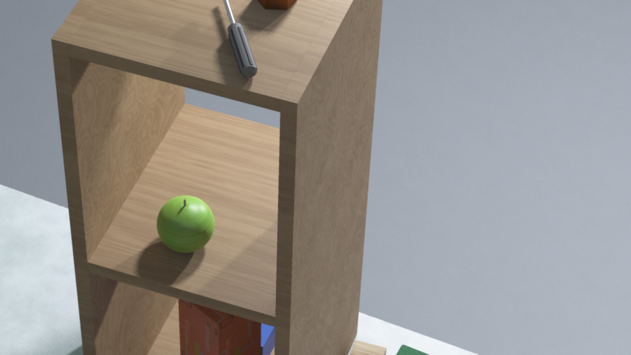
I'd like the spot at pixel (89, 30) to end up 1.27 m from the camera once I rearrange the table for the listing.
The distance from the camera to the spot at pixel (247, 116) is 3.77 m.
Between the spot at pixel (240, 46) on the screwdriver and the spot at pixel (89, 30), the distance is 0.15 m.
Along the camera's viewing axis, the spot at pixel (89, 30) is 1.66 m out.
